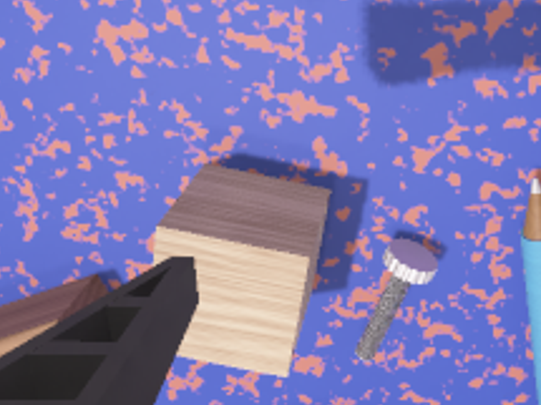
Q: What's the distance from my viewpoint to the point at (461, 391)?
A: 27 centimeters
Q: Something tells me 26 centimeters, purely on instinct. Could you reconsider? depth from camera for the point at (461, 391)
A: 27 centimeters
